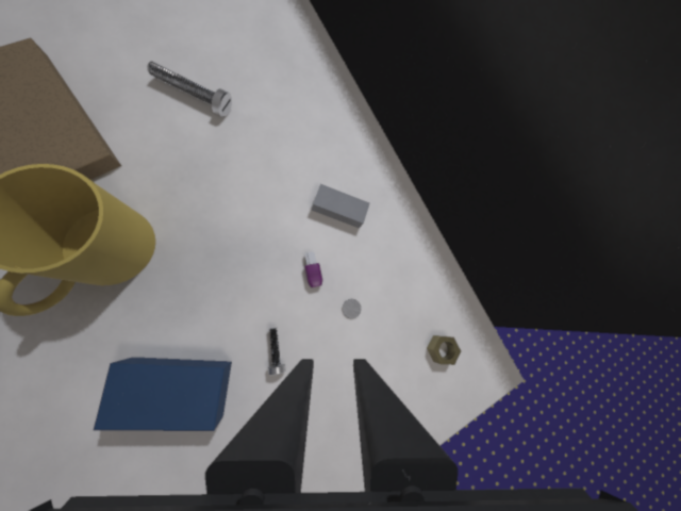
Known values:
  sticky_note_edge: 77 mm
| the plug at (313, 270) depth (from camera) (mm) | 317 |
